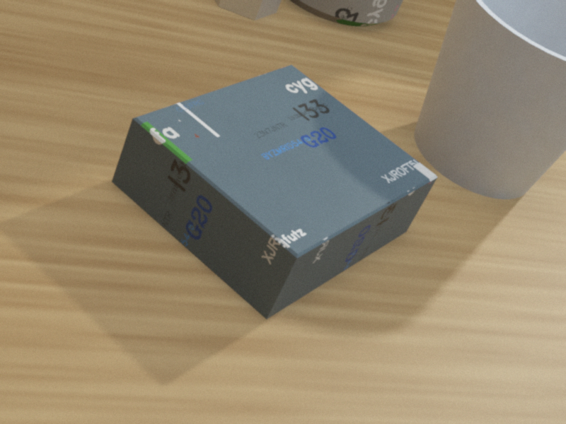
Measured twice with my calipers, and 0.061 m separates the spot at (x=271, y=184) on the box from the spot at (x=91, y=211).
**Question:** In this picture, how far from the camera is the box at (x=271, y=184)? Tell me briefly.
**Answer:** It's 0.343 m away.

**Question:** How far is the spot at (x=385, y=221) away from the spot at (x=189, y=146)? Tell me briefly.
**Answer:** I get 0.077 m.

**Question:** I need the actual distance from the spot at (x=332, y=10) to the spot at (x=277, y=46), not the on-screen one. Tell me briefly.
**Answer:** I get 0.045 m.

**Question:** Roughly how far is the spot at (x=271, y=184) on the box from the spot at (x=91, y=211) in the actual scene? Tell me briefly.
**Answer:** 0.061 m, as you mentioned.

